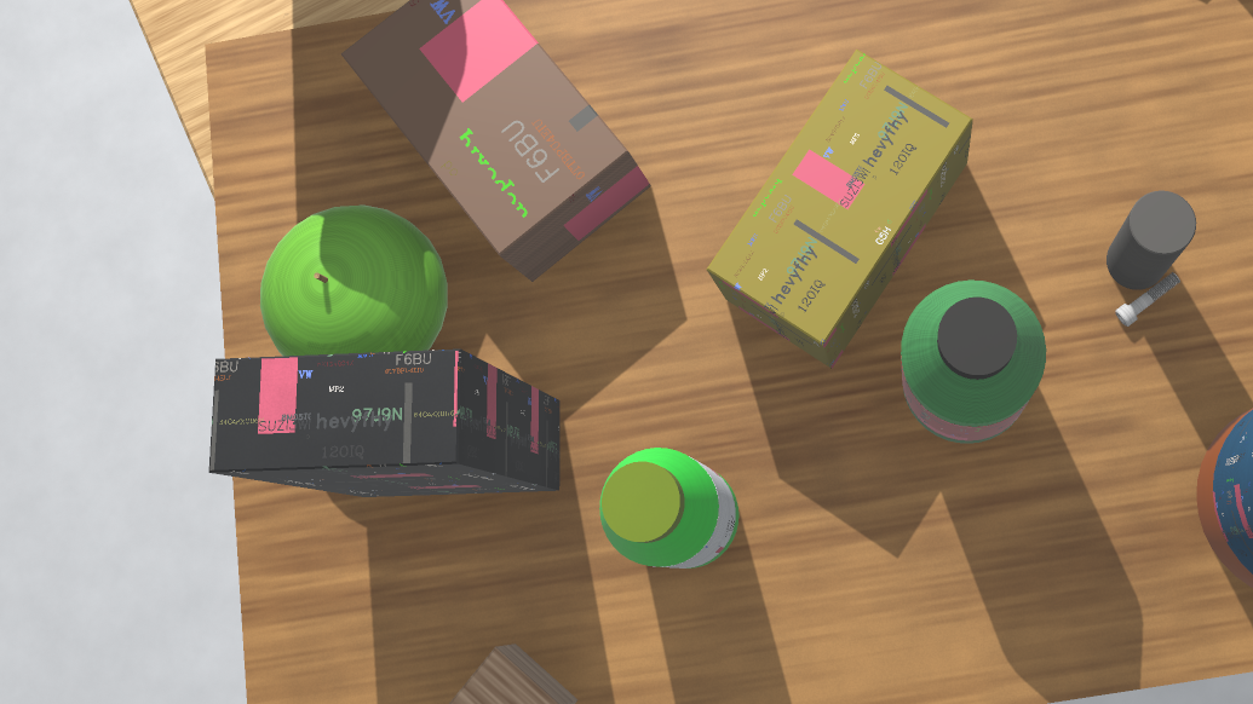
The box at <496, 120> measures 7.3 centimeters across.
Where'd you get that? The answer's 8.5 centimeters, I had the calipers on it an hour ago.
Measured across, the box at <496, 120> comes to 8.5 centimeters.
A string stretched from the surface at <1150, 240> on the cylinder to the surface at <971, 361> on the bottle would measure 12.6 centimeters.
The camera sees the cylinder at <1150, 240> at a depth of 75.8 centimeters.
